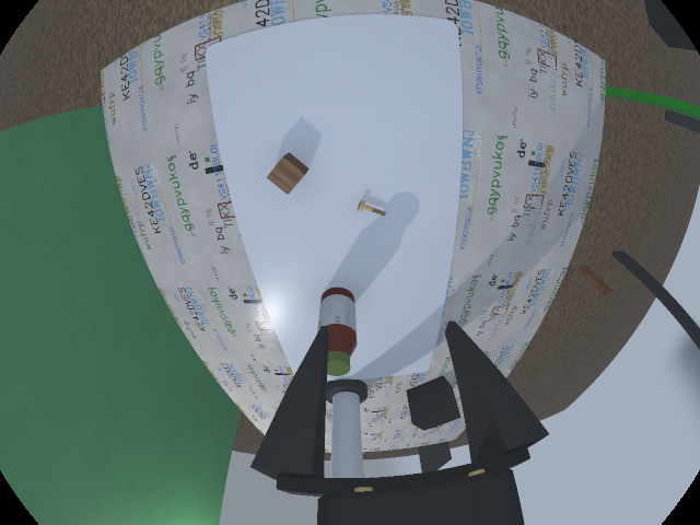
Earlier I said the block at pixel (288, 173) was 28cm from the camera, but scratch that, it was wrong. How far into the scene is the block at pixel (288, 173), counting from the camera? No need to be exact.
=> 22cm
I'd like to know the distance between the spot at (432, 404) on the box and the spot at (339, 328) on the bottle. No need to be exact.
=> 32cm
